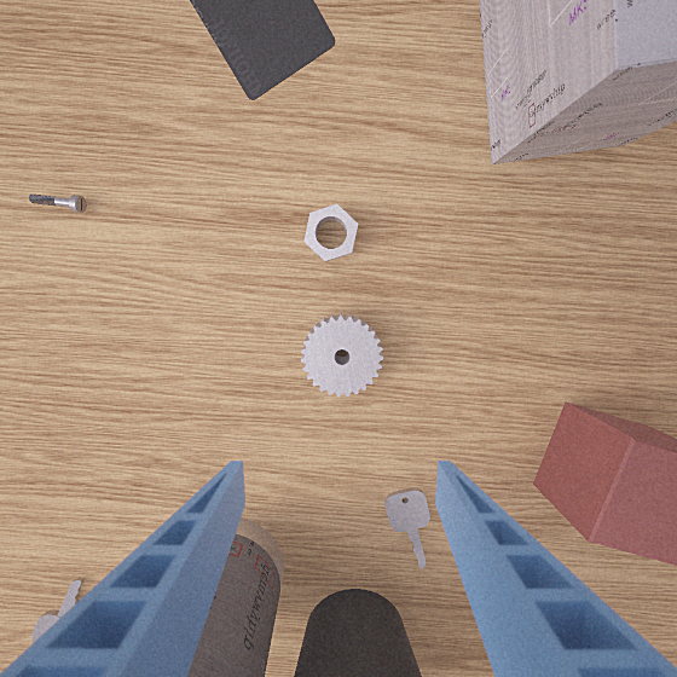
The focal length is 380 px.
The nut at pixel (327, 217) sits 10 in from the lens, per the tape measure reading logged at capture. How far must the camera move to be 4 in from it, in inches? 6 in
